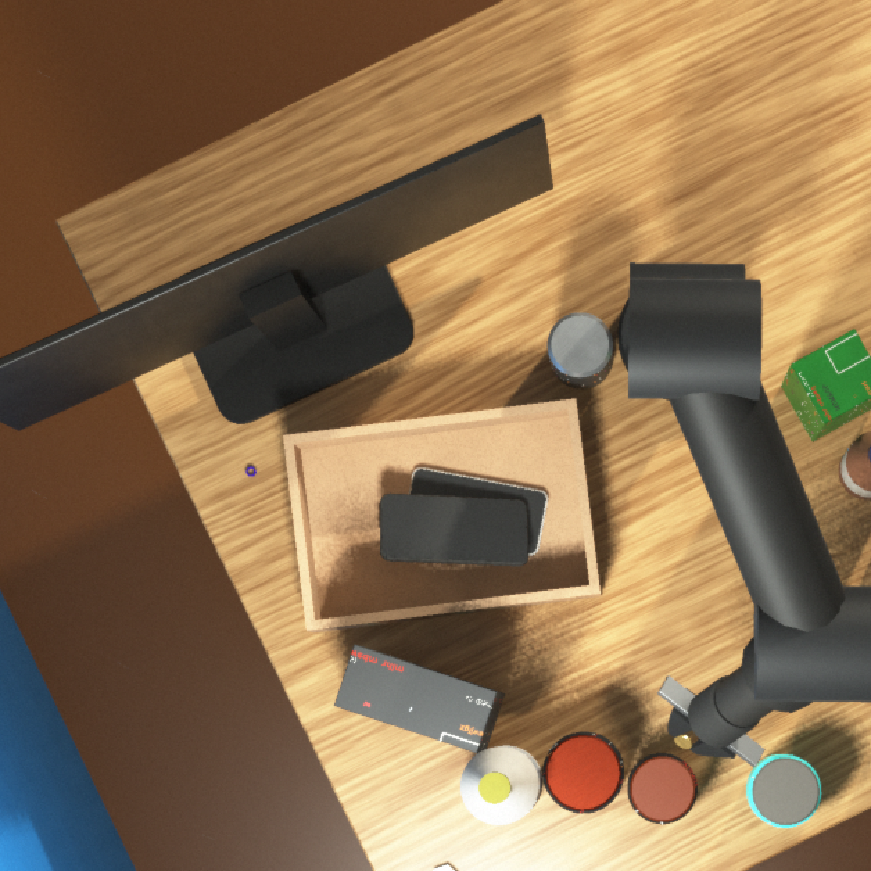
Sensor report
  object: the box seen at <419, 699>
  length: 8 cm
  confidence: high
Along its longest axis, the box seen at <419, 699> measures 8 cm.
